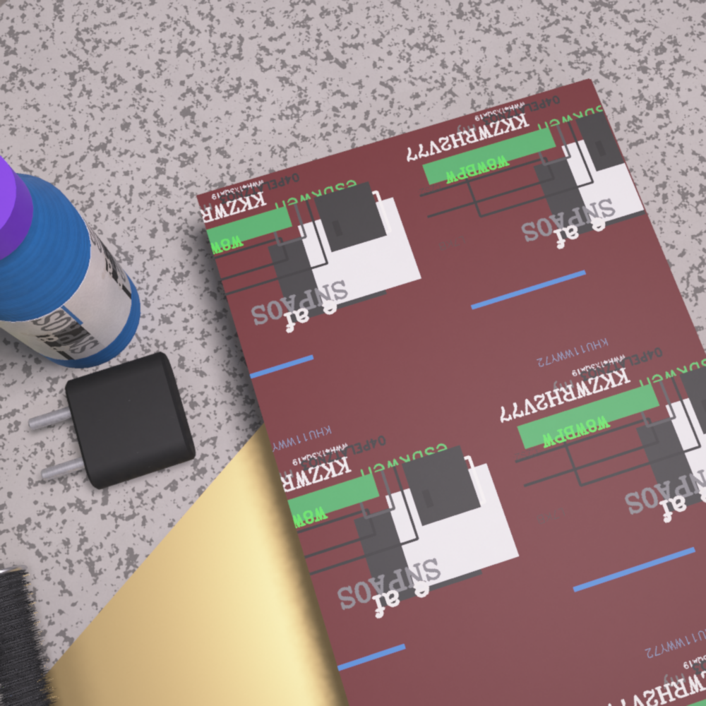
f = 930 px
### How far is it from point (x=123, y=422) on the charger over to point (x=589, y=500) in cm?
They're about 16cm apart.

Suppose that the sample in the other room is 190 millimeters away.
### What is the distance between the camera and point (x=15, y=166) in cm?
Somewhere near 36.5cm.

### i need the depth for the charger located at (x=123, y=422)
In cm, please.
It's 32.6cm away.

